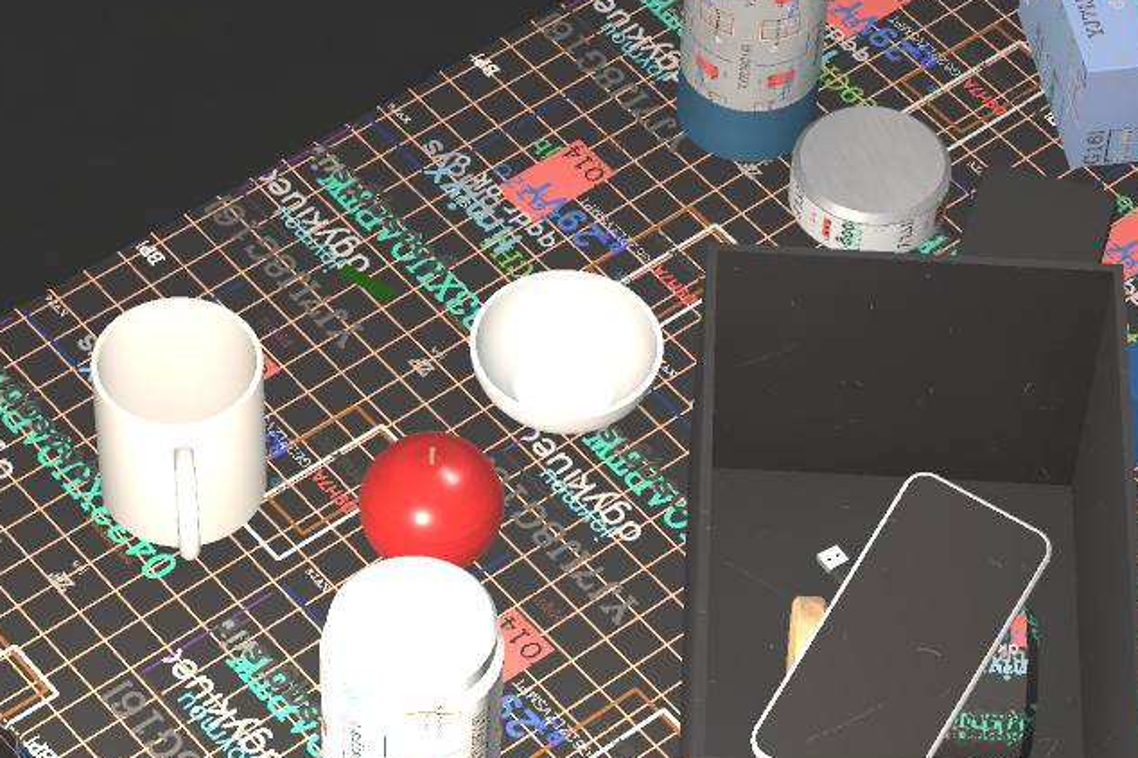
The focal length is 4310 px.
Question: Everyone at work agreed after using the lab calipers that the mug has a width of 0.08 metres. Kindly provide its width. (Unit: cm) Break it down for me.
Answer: Actual size: about 8.0 cm (given)
No estimate is needed, so the answer is 8.0 cm.
